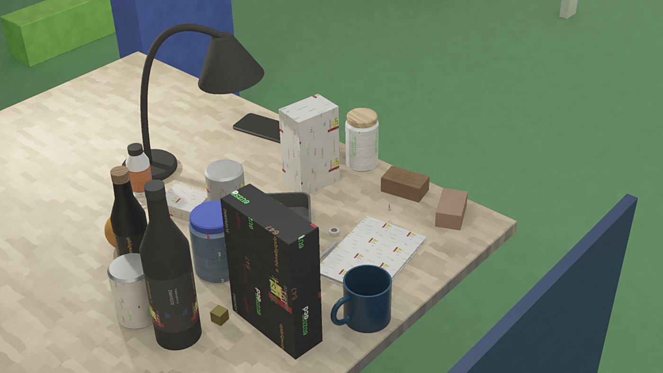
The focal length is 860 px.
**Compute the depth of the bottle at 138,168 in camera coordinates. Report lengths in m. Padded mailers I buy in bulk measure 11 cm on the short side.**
1.7

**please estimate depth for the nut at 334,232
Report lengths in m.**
1.62

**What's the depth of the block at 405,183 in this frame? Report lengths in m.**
1.71

